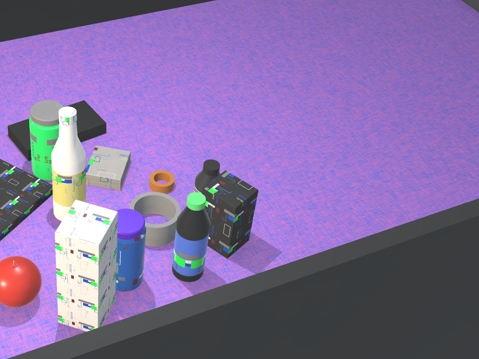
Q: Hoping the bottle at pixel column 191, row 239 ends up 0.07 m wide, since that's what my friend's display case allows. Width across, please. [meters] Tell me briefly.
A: Probably around 0.05 m.
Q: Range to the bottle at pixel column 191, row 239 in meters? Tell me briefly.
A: 1.32 m, roughly.
